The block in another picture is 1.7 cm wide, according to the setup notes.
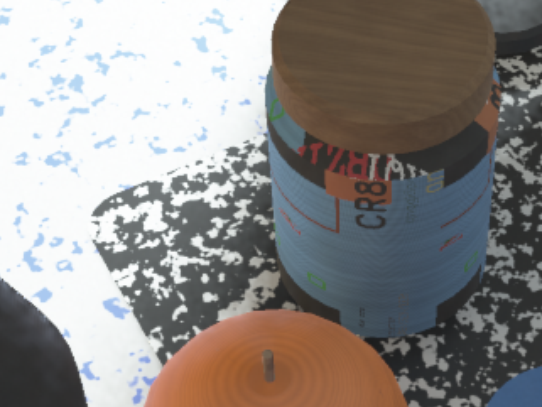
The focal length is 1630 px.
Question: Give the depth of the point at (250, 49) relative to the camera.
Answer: It's about 53.4 cm away.

